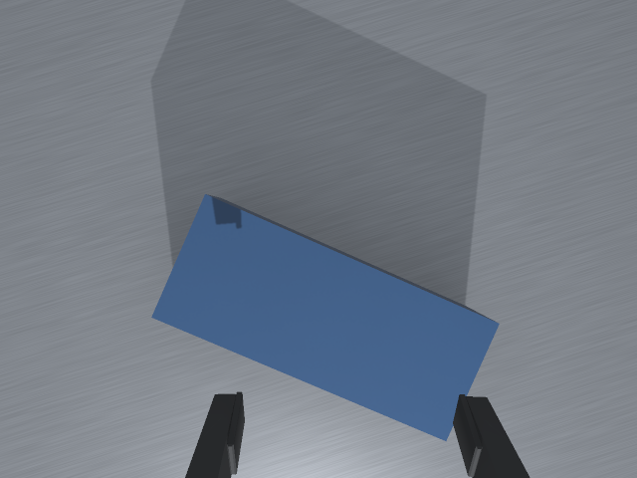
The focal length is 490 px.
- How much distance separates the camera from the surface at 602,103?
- 18 cm, roughly.
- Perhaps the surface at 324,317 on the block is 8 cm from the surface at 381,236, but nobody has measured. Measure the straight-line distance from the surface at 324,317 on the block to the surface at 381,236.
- Straight line: 4 cm.
